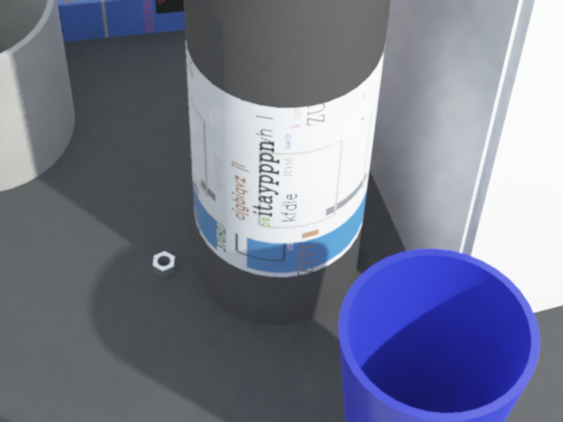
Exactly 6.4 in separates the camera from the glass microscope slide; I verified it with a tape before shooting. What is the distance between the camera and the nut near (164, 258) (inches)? Along the camera's viewing axis, the nut near (164, 258) is 23.7 in out.
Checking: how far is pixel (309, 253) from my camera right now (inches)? Measured from the camera, pixel (309, 253) is 21.4 in away.
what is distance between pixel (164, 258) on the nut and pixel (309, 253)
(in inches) The direct distance between pixel (164, 258) on the nut and pixel (309, 253) works out to 3.5 in.
